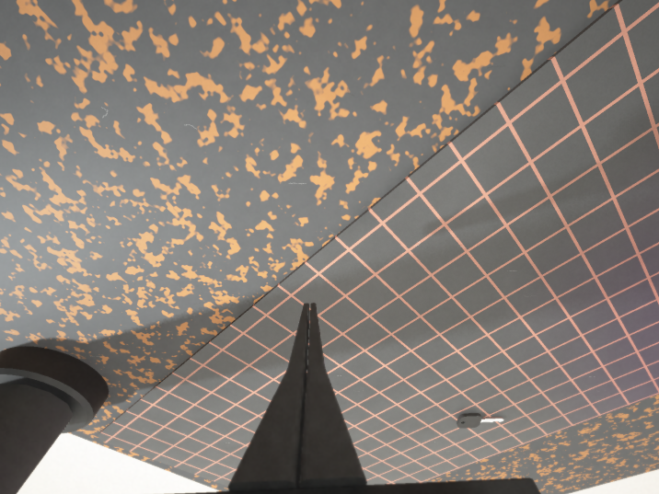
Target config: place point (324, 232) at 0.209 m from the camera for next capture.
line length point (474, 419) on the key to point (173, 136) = 0.348 m
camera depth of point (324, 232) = 0.175 m
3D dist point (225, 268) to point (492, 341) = 0.213 m
